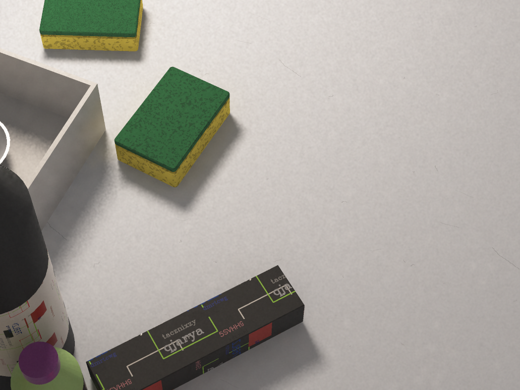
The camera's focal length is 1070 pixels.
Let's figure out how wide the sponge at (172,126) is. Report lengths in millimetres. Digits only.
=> 75
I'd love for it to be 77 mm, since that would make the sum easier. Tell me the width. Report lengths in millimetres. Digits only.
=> 75
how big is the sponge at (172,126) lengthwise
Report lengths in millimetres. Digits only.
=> 113
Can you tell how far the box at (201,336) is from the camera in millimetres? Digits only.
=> 926
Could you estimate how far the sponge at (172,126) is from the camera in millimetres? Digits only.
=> 1045
